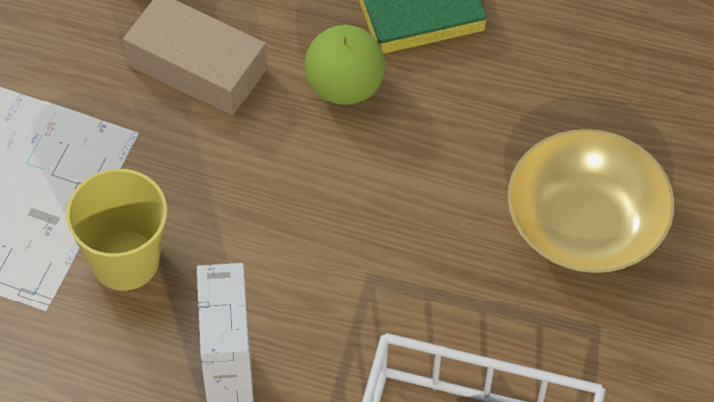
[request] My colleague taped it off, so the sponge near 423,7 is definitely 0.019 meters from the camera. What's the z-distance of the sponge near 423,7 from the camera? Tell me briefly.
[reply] 0.019 meters can't be right. It looks like about 1.9 meters.
